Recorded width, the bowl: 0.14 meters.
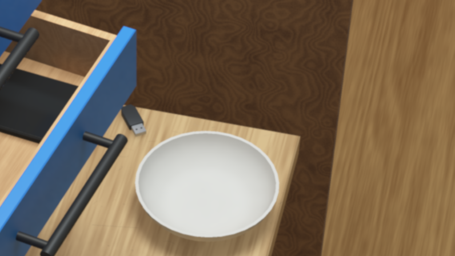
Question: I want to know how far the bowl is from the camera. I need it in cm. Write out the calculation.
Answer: Real size ≈ 14.0 cm, as given
Edges: (135, 186), (278, 186)
Size in the image = 278 - 135 = 143 px
Focal length ≈ 1730 px
Depth = focal length · real size / size in the image = 1730 · 14.0 / 143 = 169.4 cm
